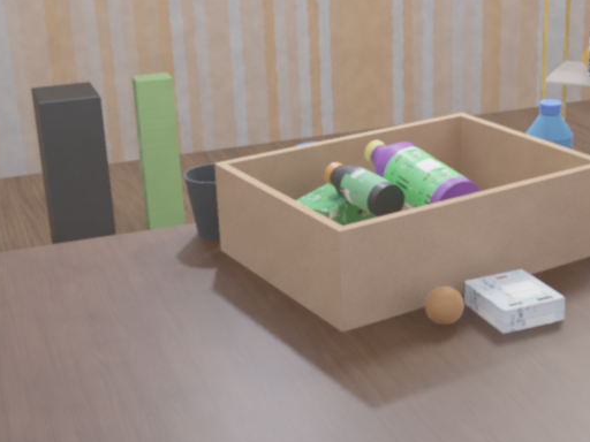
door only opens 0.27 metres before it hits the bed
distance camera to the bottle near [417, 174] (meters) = 1.34
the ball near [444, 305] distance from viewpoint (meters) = 1.23
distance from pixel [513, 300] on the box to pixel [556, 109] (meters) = 0.41
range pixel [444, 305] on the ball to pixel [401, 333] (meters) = 0.06
